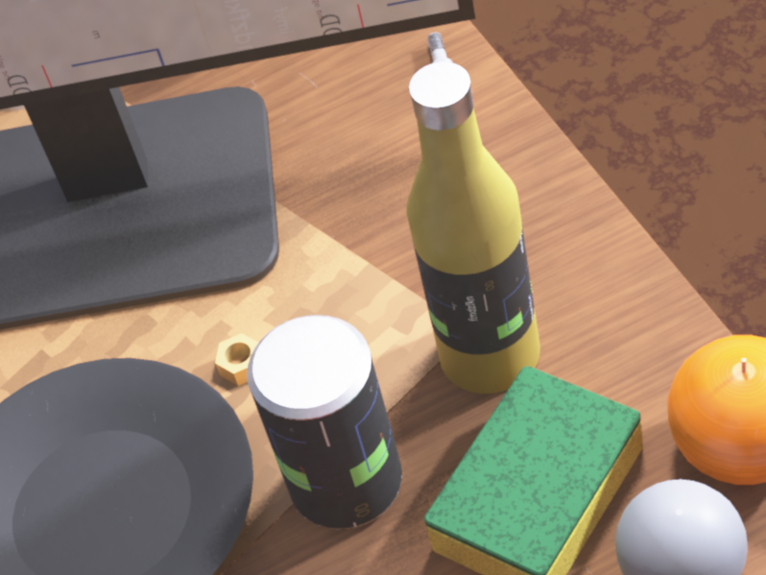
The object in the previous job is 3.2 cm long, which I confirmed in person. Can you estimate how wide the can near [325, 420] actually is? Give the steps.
Depth ~ 96.7 cm
Edge pixels: (270, 441), (383, 403)
Span in the image = sqrt((383 - 270)**2 + (441 - 403)**2) = 119 px
Focal length ~ 1820 px
Real span = depth * span in the image / focal length = 96.7 * 119 / 1820 = 6.3 cm
